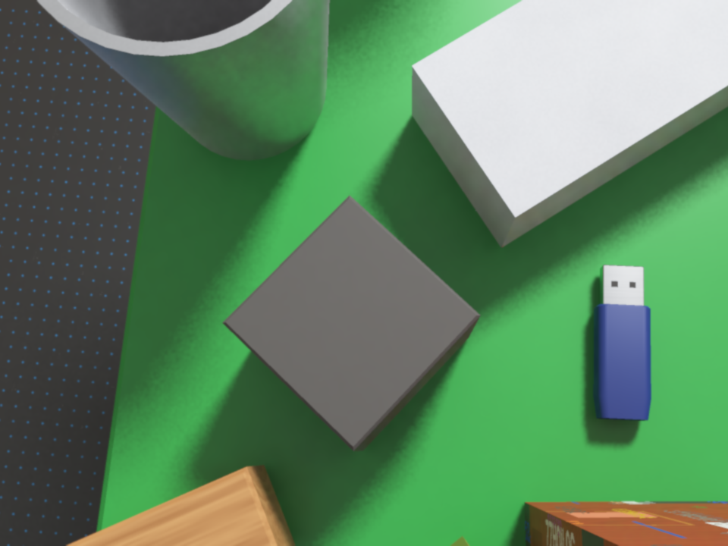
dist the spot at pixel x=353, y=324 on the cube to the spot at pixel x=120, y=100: 981 mm.
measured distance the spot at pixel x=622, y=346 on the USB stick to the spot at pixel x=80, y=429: 903 mm.
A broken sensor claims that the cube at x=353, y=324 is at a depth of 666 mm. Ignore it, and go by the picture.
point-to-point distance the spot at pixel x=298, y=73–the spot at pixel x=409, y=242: 68 mm.
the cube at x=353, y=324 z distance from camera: 210 mm.
